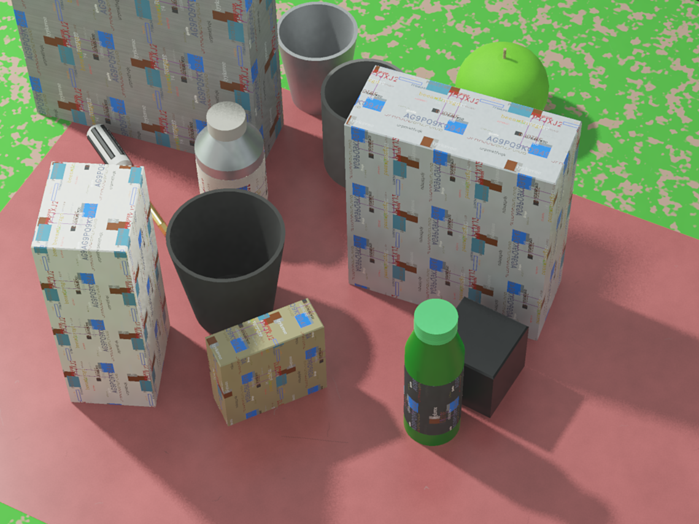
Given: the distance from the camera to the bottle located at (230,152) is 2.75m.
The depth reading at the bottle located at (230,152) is 2.75m.
